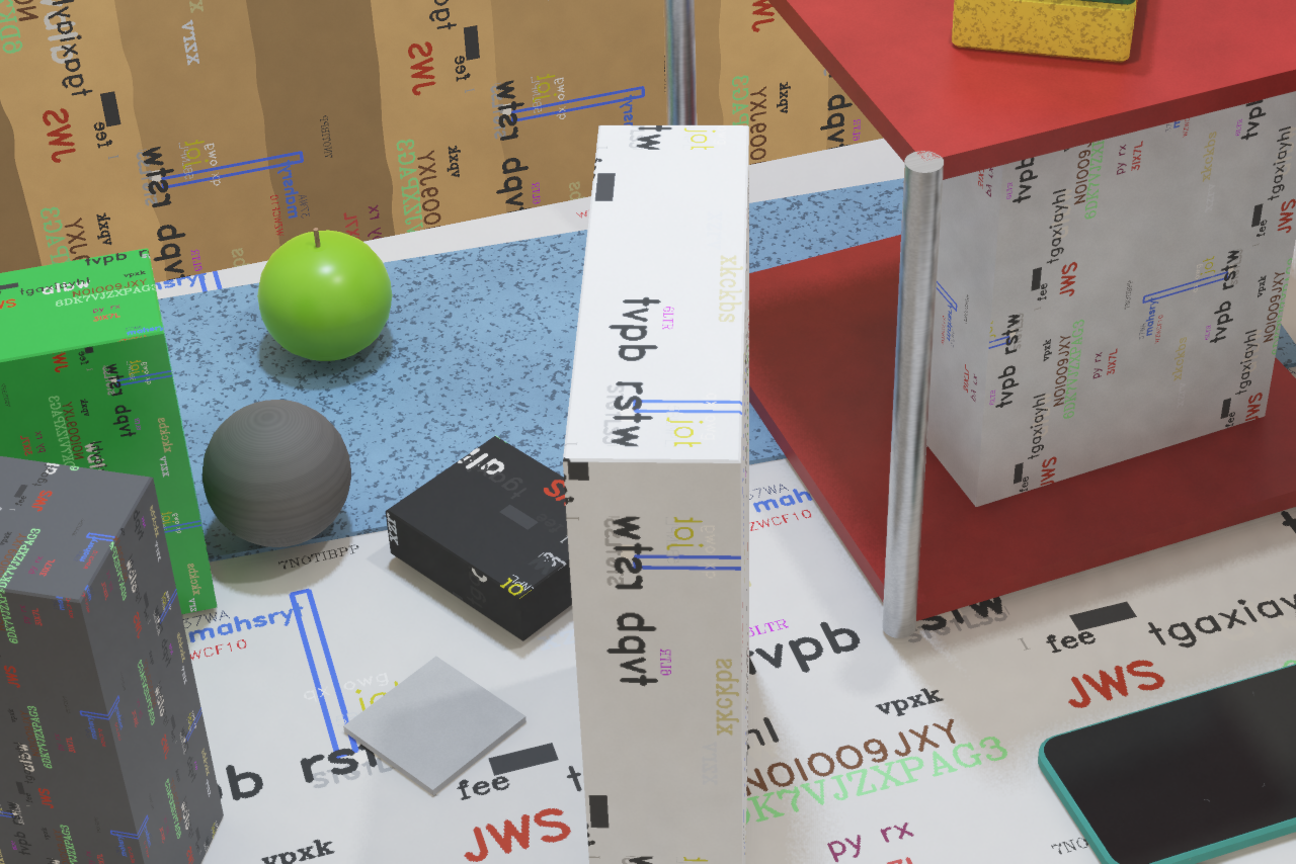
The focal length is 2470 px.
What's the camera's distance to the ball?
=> 108.5cm
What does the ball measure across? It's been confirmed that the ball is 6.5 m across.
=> Roughly 6.5cm. The 6.5 m figure must have the wrong number or unit.
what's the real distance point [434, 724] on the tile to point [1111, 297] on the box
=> 34.4cm
